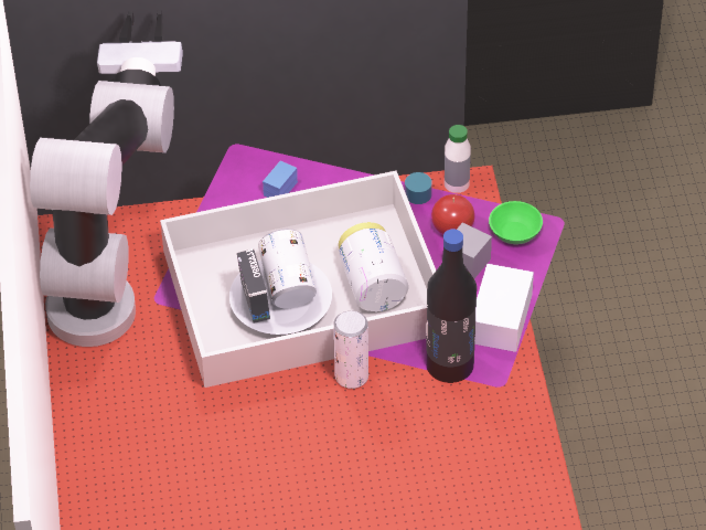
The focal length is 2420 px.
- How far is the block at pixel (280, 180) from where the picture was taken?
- 4.05 m.
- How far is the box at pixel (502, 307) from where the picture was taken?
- 3.83 m.
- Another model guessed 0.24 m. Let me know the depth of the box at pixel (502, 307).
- 3.83 m.
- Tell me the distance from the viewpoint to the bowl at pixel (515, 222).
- 4.02 m.
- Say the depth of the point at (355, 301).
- 3.91 m.
